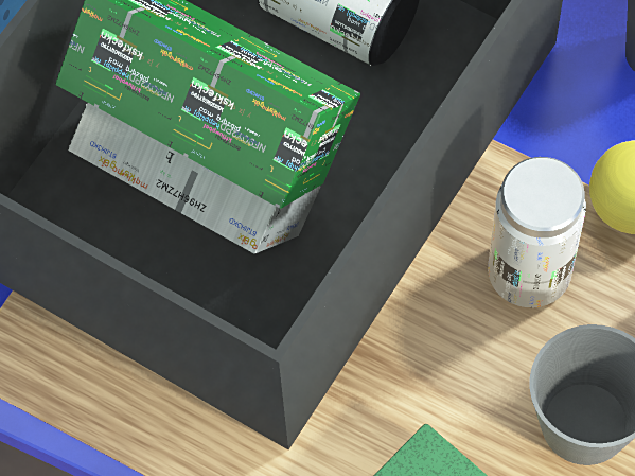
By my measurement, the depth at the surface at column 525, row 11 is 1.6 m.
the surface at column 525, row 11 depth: 1.6 m.
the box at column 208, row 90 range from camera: 1.5 m.
